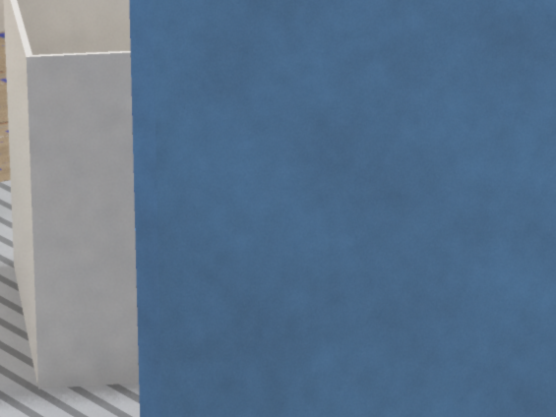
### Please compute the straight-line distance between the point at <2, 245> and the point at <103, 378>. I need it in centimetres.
32 cm

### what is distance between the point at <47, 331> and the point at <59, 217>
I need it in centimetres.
8 cm

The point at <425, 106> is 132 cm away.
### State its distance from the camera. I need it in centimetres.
132 cm

